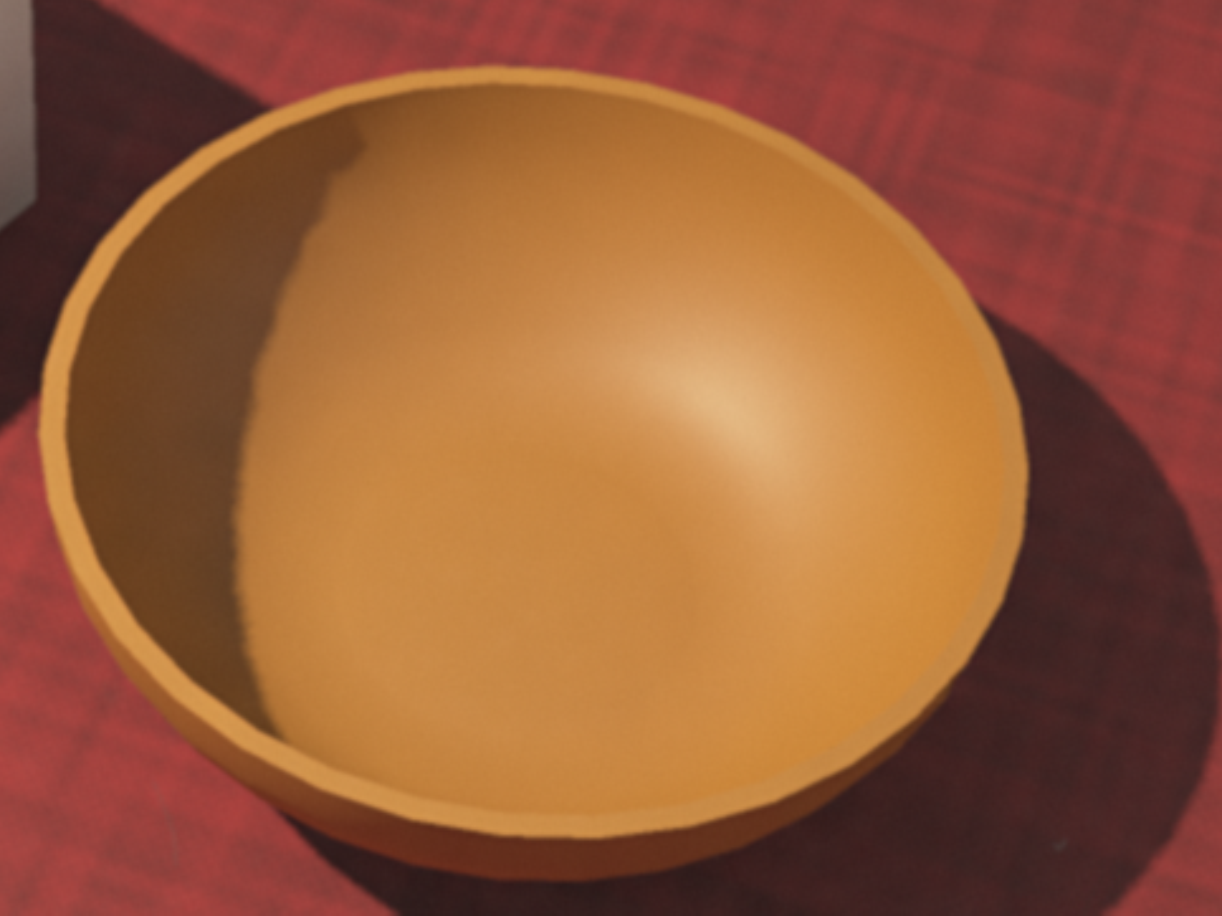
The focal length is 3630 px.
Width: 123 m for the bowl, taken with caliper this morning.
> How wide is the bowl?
123 m can't be right. It looks like about 123 mm.
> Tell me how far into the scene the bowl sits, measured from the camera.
501 mm
